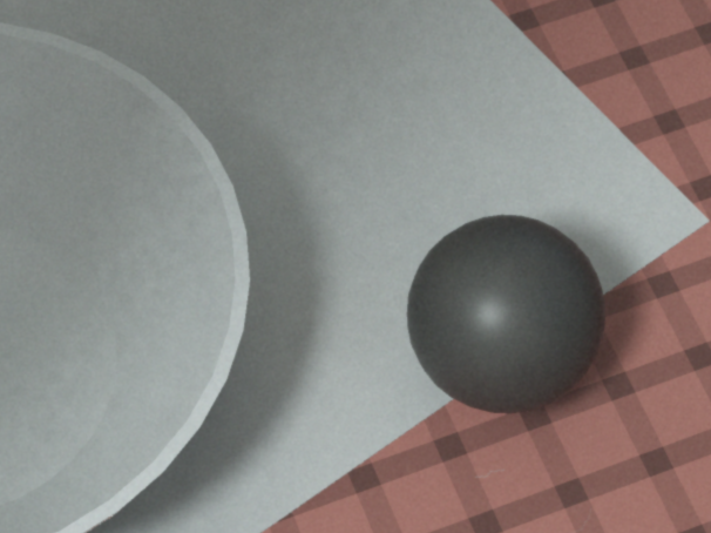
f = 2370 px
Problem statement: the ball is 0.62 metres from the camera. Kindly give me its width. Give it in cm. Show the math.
Depth = 62.0 cm, as given
Opposite edges: (407, 314), (604, 314)
Size in pixels = 604 - 407 = 197 px
Actual size = depth · size in pixels / focal length = 62.0 · 197 / 2370 = 5.2 cm
